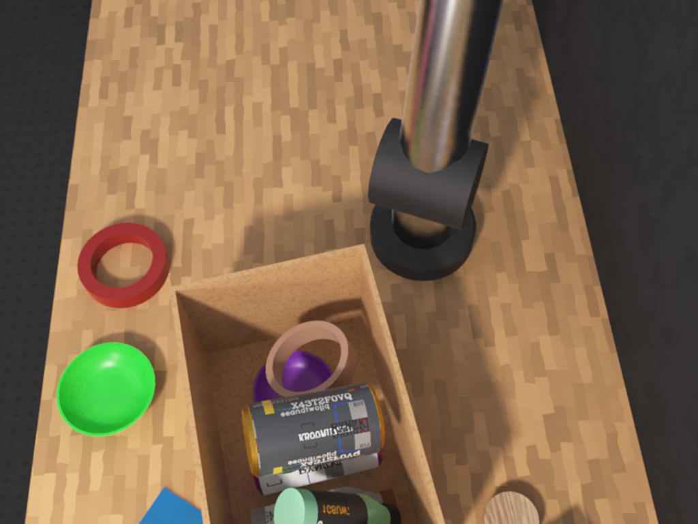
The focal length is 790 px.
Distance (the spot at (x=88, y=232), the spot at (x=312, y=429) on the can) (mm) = 476
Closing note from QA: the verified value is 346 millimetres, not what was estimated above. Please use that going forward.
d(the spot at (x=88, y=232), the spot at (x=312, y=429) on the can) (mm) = 346
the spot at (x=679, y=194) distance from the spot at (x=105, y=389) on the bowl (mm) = 470
